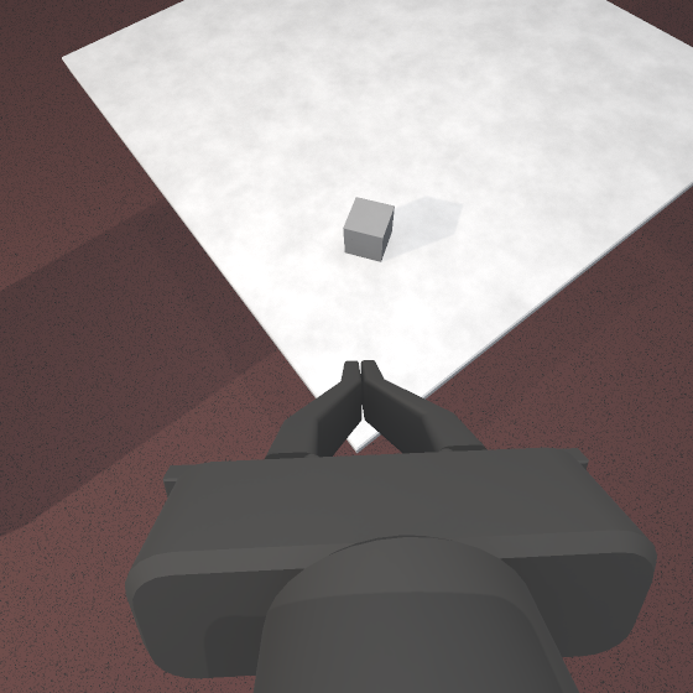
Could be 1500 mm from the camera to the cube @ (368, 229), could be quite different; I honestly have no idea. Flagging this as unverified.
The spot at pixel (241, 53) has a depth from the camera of 620 mm.
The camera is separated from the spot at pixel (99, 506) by 1075 mm.
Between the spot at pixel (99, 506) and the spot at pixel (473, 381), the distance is 1133 mm.
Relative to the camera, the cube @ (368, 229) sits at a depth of 426 mm.
